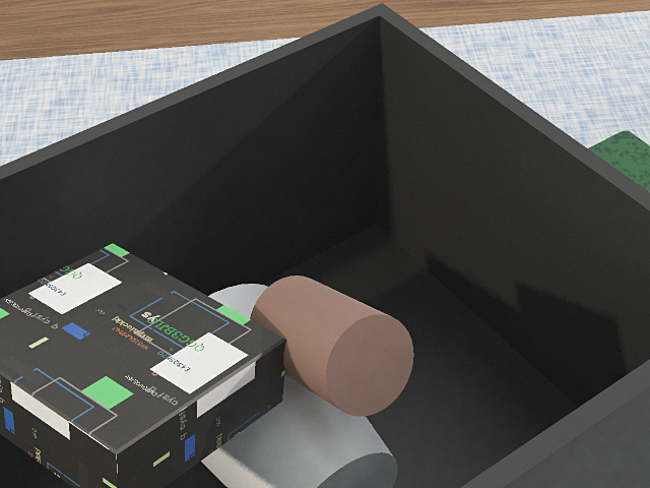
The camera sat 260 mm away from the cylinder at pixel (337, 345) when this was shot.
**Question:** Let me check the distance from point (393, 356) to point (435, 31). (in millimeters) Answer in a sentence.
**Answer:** I get 269mm.

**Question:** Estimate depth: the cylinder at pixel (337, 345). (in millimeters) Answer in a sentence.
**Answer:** The depth is 260mm.

